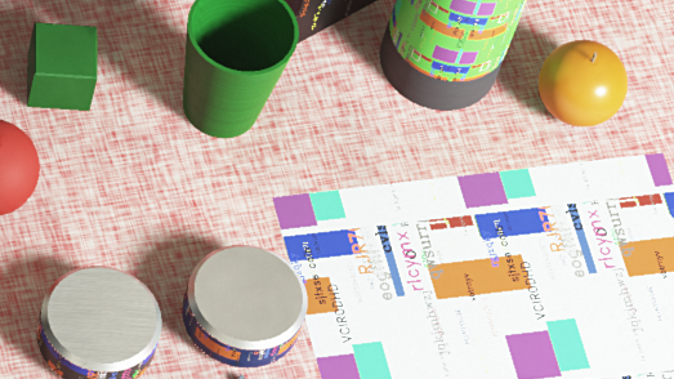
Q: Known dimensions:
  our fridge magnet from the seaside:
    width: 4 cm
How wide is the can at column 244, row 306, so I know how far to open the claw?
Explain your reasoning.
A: Distance from the camera ≈ 297.0 cm
Edge pixels: (186, 287), (301, 325)
Size in the image = √((301 - 186)² + (325 - 287)²) = 121 px
Focal length ≈ 4240 px
True size = distance from the camera × size in the image / focal length = 297.0 × 121 / 4240 = 8.5 cm
